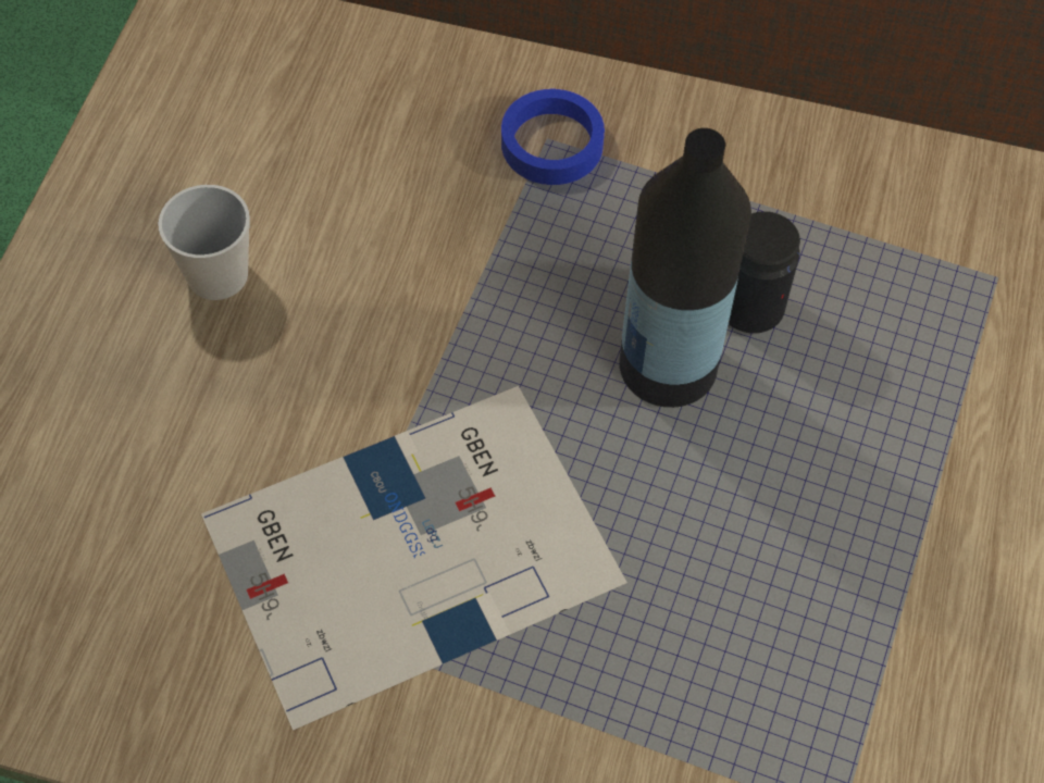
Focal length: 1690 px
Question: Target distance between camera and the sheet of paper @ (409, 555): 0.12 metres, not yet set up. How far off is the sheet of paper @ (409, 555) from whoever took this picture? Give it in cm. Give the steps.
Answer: Actual span ≈ 29.7 cm
Opposite edges: (247, 622), (570, 480)
Apparent span = √((570 - 247)² + (622 - 480)²) = 353 px
Depth = focal length · actual span / apparent span = 1690 · 29.7 / 353 = 142.2 cm
